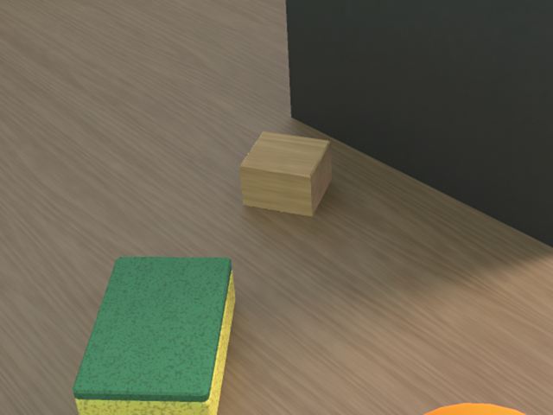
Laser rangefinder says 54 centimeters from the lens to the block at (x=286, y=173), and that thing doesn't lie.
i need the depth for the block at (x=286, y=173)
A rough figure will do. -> Seen from the camera, the block at (x=286, y=173) lies at a depth of 54 centimeters.
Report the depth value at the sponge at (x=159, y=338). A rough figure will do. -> Relative to the camera, the sponge at (x=159, y=338) sits at a depth of 43 centimeters.
